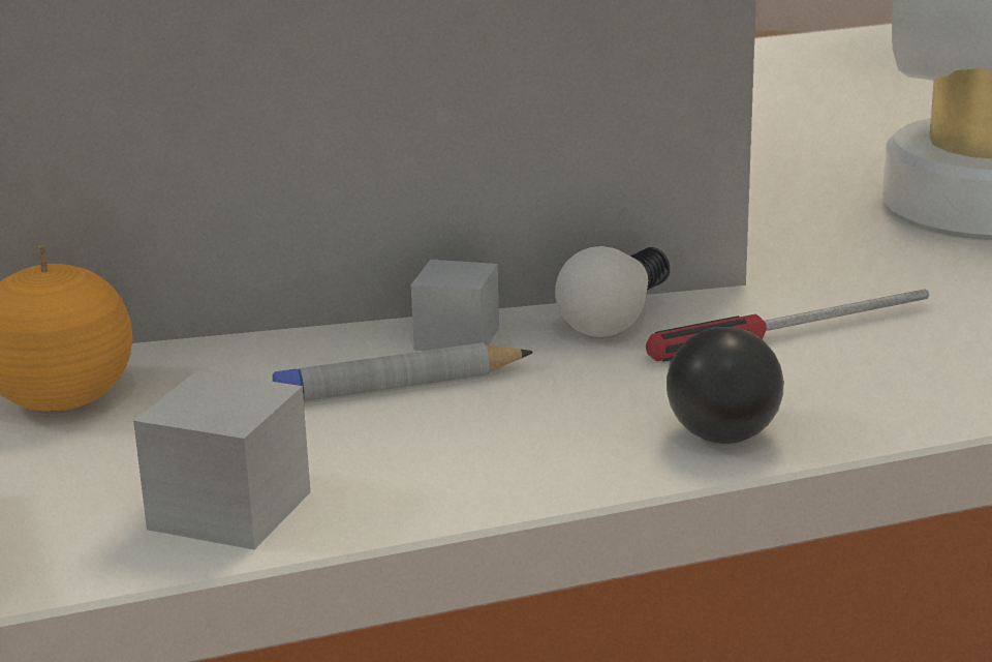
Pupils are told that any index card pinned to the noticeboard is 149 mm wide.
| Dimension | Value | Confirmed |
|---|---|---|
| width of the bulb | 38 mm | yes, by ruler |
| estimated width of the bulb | 38 mm |
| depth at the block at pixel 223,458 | 565 mm |
